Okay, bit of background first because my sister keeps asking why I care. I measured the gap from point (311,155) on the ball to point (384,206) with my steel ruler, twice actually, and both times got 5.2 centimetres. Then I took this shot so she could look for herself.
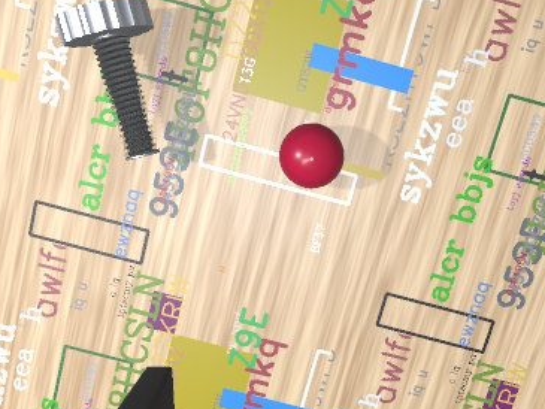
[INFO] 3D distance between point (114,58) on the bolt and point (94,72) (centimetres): 3
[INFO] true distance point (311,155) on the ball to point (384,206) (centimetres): 5.2
